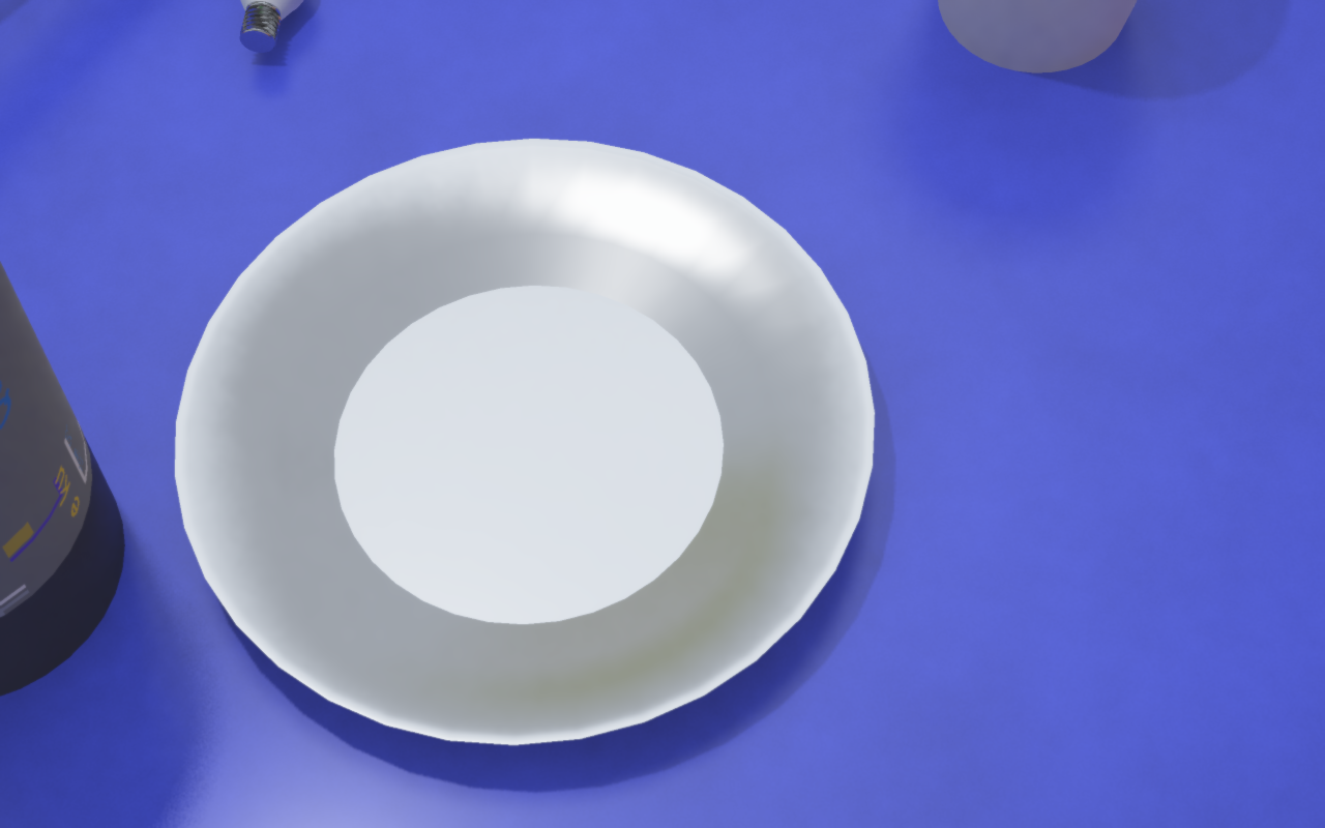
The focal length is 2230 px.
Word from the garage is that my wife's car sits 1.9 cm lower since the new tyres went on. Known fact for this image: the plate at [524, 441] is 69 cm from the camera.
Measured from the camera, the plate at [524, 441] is 69 cm away.
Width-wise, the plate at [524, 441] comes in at 21 cm.
